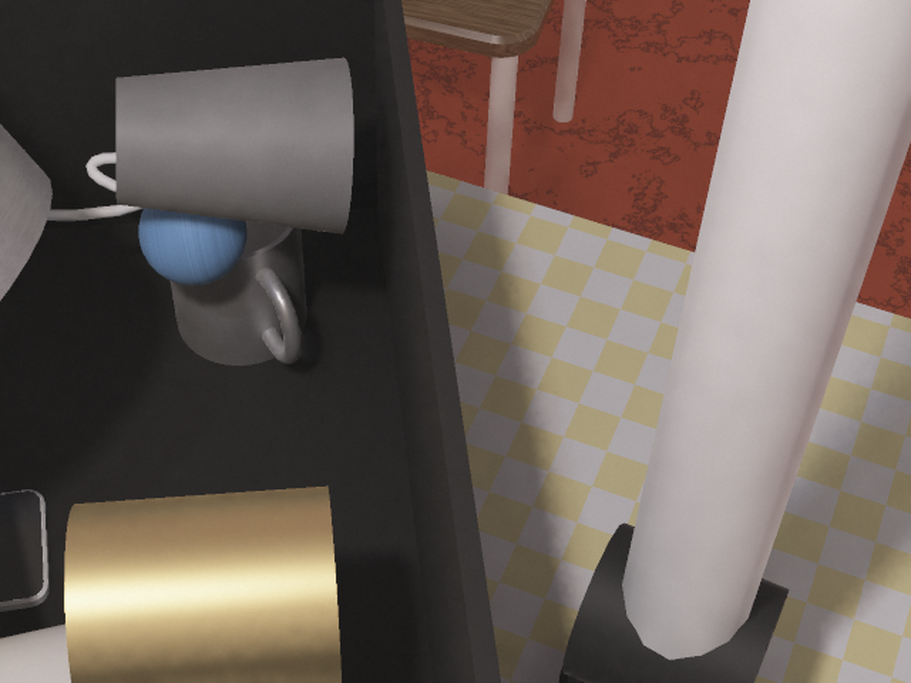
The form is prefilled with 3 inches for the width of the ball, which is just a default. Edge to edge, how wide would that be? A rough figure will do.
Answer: Roughly 2 inches.
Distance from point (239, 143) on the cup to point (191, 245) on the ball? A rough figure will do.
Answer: Roughly 3 inches.
